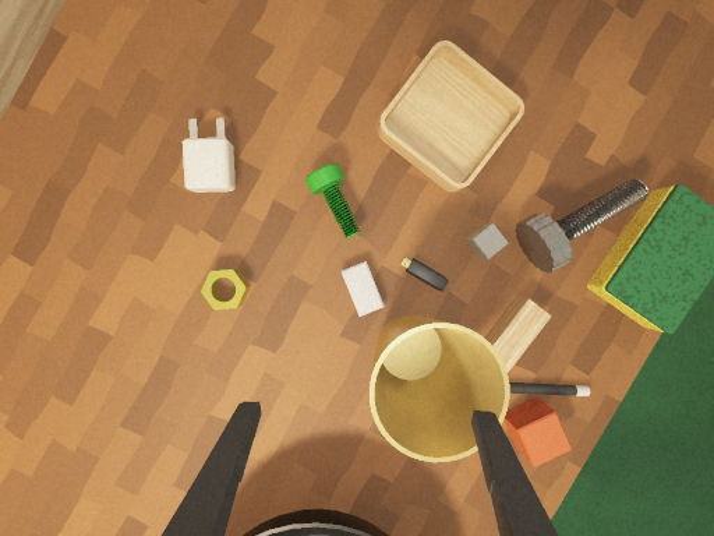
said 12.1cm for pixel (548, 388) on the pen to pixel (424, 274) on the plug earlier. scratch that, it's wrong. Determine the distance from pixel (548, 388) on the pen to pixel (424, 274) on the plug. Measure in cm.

around 14.8cm

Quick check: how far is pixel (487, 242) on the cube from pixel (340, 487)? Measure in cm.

around 25cm

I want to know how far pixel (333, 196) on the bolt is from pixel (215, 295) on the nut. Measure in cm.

around 12.9cm

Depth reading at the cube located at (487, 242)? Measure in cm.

around 32.3cm

